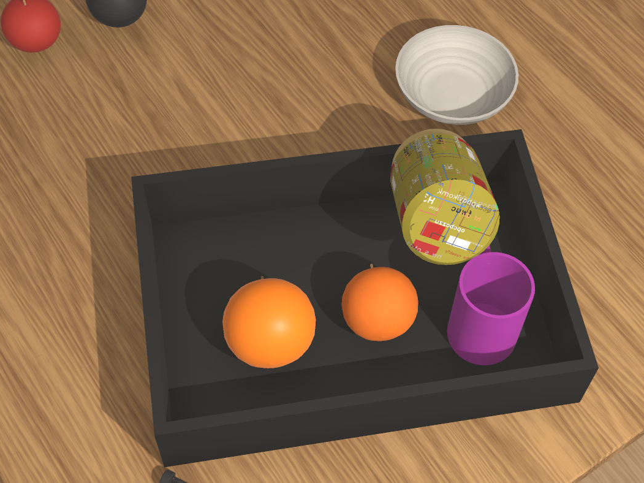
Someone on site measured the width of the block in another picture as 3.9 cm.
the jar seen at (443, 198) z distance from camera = 91.8 cm
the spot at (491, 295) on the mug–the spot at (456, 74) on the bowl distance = 28.9 cm
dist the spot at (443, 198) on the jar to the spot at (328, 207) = 20.1 cm
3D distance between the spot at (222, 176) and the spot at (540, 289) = 32.2 cm
